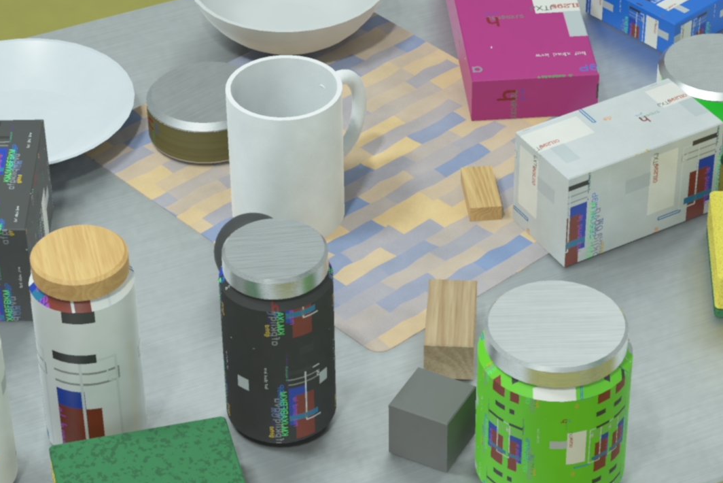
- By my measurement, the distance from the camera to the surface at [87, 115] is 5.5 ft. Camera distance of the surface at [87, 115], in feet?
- 5.5 ft
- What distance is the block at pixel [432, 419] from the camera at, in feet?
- Approximately 4.5 ft
